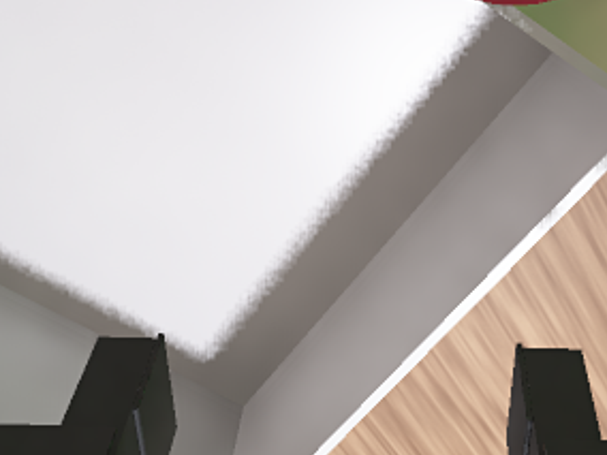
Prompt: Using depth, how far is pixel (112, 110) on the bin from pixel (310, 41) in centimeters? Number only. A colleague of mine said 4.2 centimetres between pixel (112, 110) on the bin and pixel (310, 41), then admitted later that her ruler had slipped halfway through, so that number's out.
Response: 5.6

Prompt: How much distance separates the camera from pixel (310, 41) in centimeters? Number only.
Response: 24.2

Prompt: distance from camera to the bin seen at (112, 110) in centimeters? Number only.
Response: 25.9

